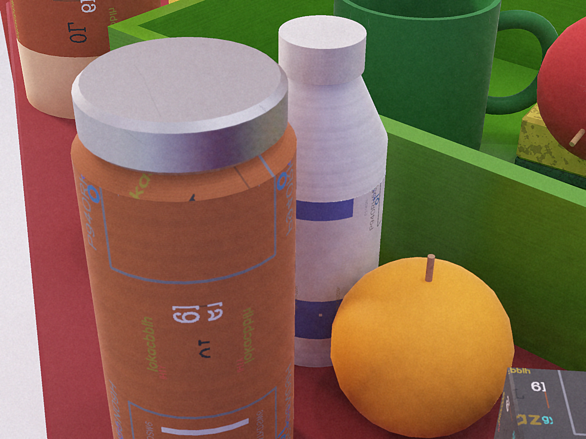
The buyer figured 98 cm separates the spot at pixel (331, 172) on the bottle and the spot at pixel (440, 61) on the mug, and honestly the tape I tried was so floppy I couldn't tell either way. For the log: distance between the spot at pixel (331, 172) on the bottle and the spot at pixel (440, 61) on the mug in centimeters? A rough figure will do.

16 cm

